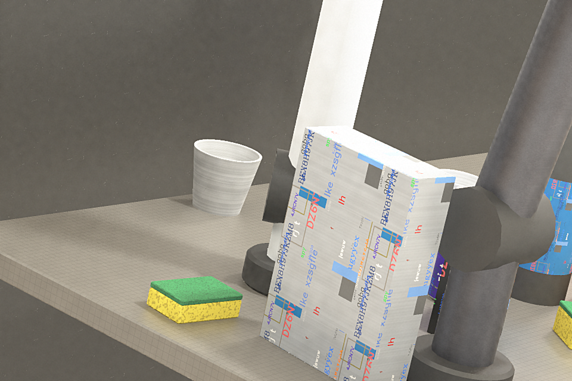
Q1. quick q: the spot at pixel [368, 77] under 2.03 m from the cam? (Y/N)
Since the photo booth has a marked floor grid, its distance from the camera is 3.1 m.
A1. N

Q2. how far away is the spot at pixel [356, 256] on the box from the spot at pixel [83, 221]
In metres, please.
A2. 0.48 m

